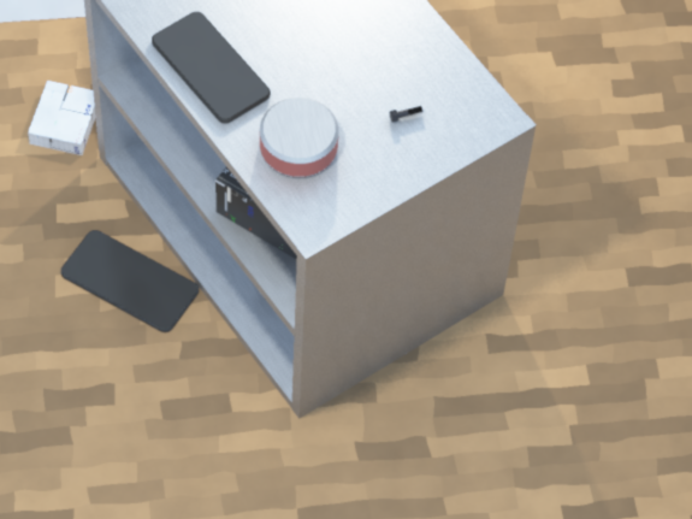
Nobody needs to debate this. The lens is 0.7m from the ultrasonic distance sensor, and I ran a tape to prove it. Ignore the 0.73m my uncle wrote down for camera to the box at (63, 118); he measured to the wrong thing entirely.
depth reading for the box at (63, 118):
2.92m
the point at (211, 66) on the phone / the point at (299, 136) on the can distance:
0.15m
